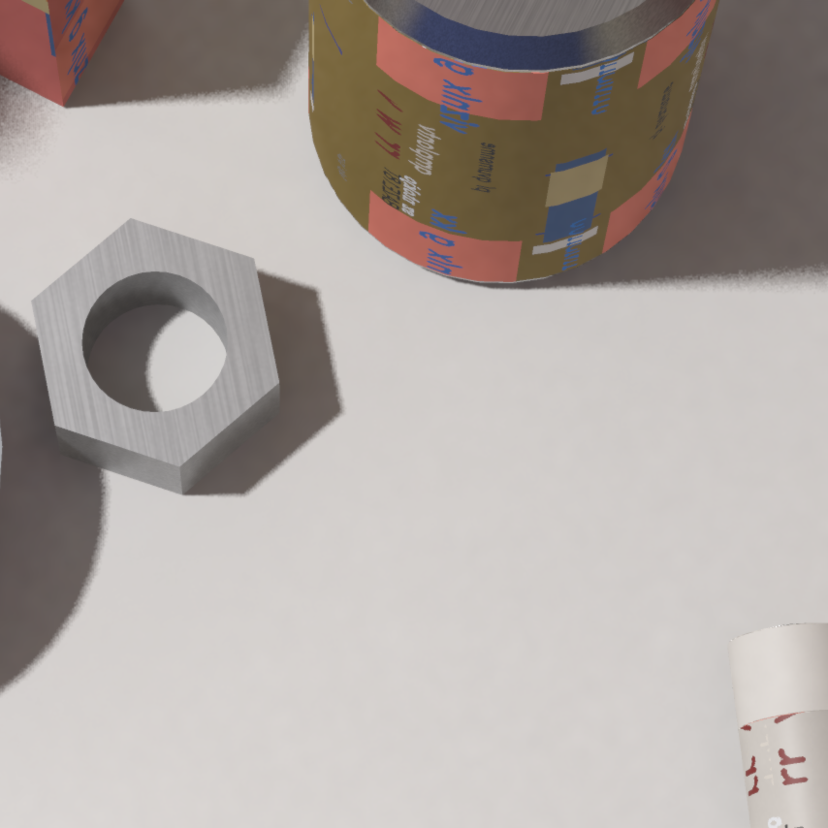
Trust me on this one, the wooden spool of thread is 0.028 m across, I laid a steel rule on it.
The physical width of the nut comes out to 0.038 m.
